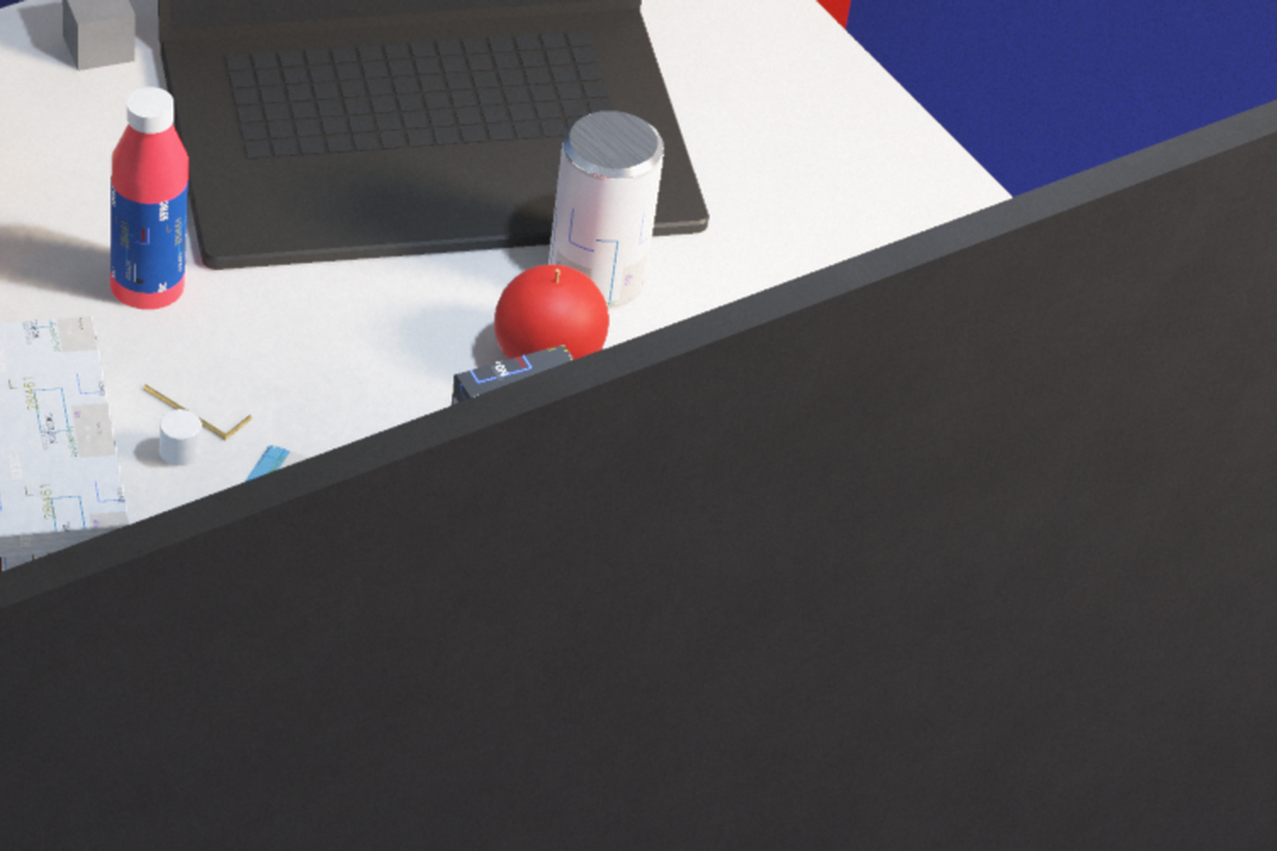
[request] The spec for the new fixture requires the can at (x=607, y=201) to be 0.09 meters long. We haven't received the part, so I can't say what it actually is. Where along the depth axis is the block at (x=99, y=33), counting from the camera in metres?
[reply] About 2.71 meters
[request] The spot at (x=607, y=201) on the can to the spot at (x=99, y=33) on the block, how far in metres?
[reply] About 0.42 meters
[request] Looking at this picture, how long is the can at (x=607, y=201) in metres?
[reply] About 0.11 meters
